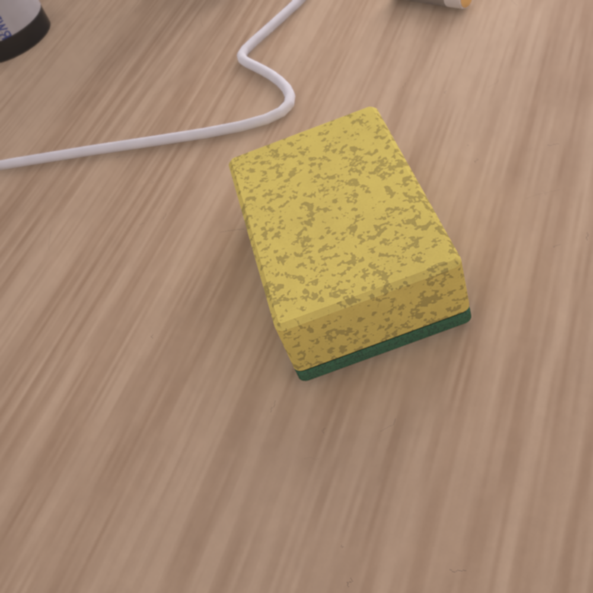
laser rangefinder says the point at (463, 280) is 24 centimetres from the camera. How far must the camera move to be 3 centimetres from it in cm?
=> Going by the figure you gave, it's 21 centimetres.
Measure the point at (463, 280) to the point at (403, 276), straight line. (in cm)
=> The segment joining the point at (463, 280) and the point at (403, 276) has a length of 2 centimetres.
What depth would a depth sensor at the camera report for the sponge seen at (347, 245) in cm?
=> The sponge seen at (347, 245) is at a depth of 25 centimetres.
